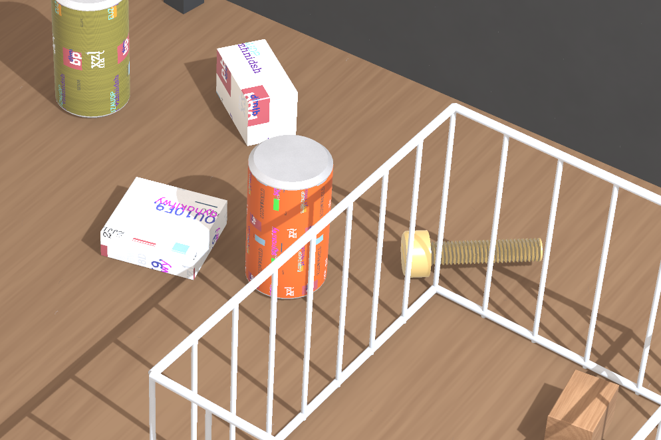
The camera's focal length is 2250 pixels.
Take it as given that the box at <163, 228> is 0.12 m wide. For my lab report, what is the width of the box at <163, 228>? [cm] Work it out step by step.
Physical span ≈ 12.0 cm (from the question)
There's nothing to calculate: the width is 12.0 cm.
